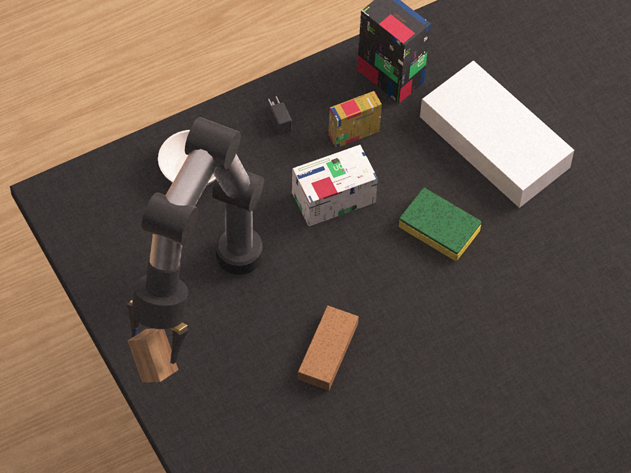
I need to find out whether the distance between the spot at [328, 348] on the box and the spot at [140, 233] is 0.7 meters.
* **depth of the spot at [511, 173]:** 3.3 meters
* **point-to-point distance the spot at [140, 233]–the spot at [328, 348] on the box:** 0.4 meters
